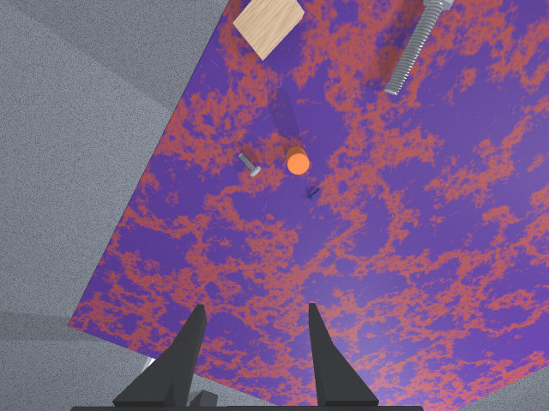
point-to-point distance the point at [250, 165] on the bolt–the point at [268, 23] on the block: 18.4 centimetres
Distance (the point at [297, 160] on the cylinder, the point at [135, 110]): 109.7 centimetres
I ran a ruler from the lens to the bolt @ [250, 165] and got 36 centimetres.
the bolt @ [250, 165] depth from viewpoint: 36 centimetres
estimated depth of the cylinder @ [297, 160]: 32.7 centimetres
